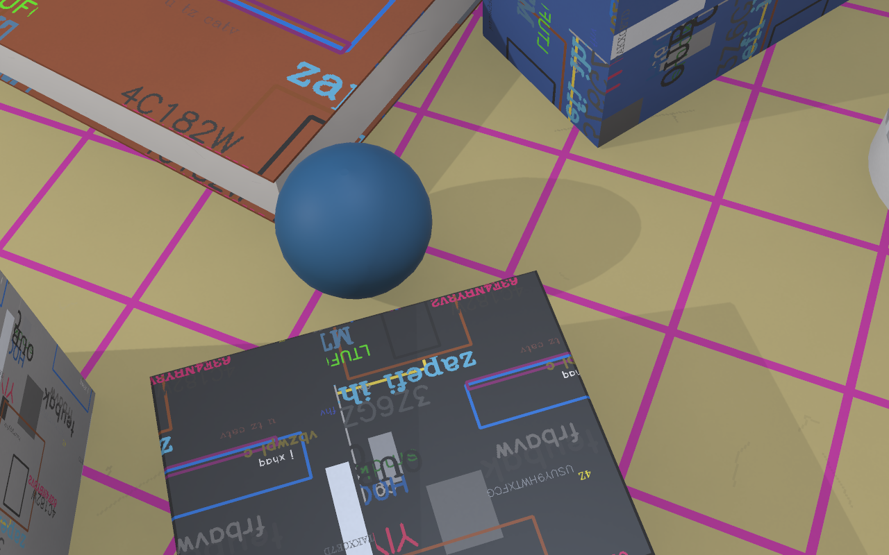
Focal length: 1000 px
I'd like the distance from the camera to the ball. about 234 millimetres
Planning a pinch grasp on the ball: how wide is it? about 38 millimetres
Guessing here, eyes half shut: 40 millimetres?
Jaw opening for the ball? about 38 millimetres
